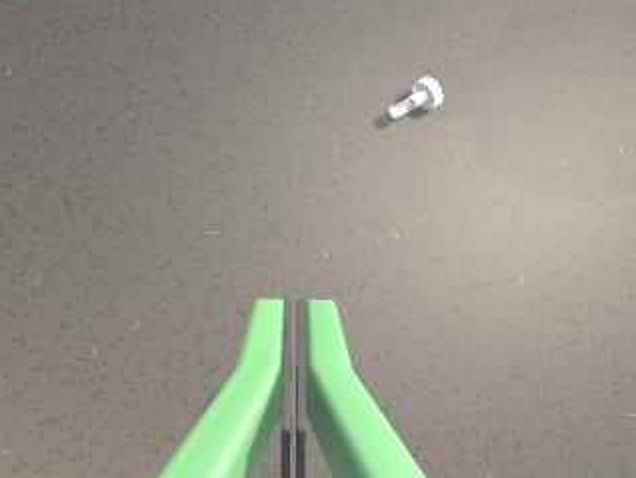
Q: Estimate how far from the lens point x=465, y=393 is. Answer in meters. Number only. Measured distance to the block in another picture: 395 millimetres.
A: 0.331
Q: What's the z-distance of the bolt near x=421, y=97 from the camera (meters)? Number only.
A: 0.374
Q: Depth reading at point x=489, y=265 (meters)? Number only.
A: 0.359
